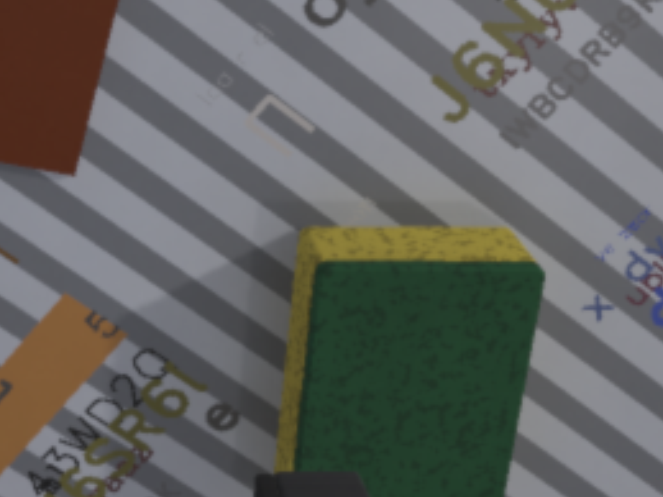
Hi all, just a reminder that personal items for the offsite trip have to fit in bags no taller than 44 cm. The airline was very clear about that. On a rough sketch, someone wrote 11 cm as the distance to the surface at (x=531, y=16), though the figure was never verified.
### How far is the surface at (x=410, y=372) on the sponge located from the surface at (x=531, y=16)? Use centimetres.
11.5 cm

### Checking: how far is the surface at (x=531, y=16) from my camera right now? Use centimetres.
40.8 cm

